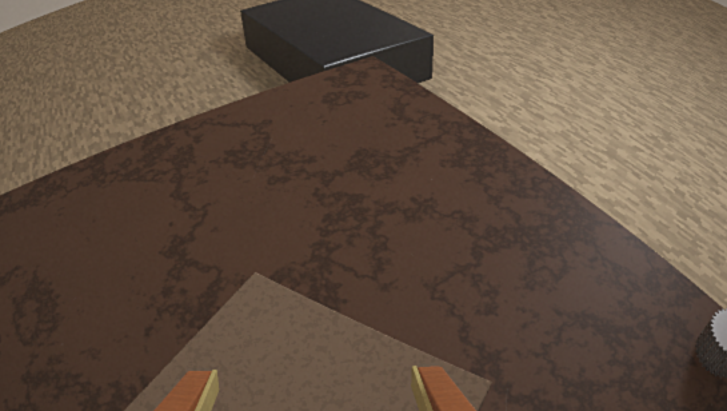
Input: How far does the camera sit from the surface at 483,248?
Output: 35.2 cm
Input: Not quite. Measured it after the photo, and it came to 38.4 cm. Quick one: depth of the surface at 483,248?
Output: 38.4 cm
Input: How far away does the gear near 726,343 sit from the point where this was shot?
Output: 27.4 cm
